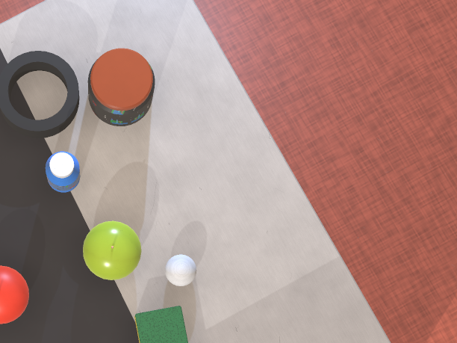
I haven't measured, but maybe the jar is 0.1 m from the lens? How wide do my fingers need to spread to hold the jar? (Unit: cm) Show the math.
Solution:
Distance ≈ 165.5 cm
Opposite edges: (88, 87), (154, 87)
Size in the image = 154 - 88 = 66 px
Focal length ≈ 1340 px
Actual size = distance × size in the image / focal length = 165.5 × 66 / 1340 = 8.2 cm
